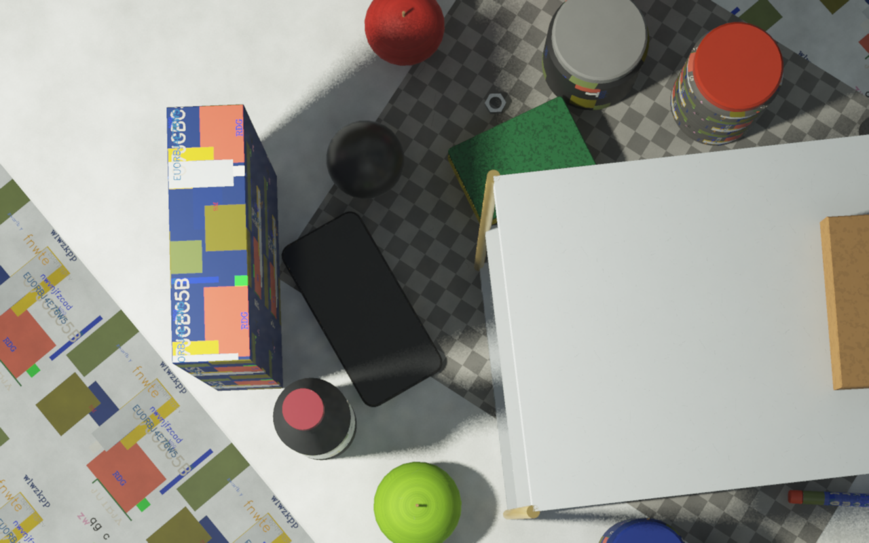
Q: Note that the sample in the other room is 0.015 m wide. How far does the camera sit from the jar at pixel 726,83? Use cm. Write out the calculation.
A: Actual size ≈ 7.5 cm
Endpoints: (686, 60), (766, 107)
Size in the image = √((766 - 686)² + (107 - 60)²) = 93 px
Focal length ≈ 1900 px
Distance from the camera = focal length · actual size / size in the image = 1900 · 7.5 / 93 = 153.2 cm
